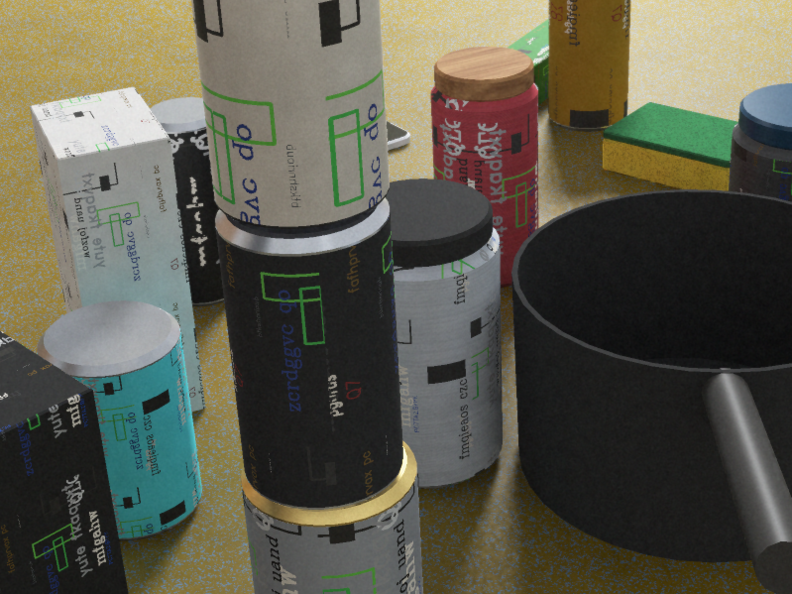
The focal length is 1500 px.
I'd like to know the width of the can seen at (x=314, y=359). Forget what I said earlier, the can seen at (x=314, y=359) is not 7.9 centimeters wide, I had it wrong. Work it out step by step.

Depth ≈ 57.8 cm
Edge pixels: (232, 363), (397, 351)
Size in the image = √((397 − 232)² + (363 − 351)²) = 165 px
Actual size = depth × size in the image ÷ focal length = 57.8 × 165 ÷ 1500 = 6.4 cm
